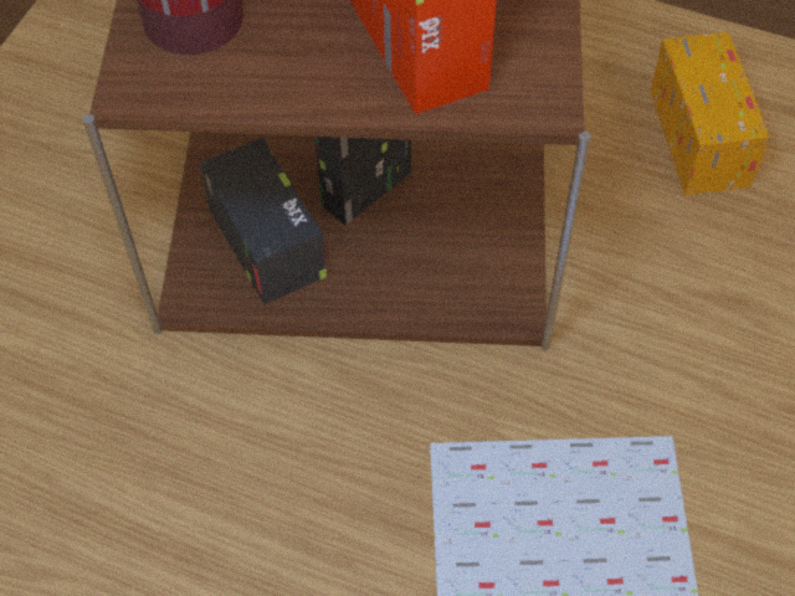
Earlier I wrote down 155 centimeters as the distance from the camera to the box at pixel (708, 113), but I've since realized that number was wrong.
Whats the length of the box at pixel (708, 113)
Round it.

about 16 centimeters

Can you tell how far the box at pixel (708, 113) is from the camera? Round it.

about 118 centimeters

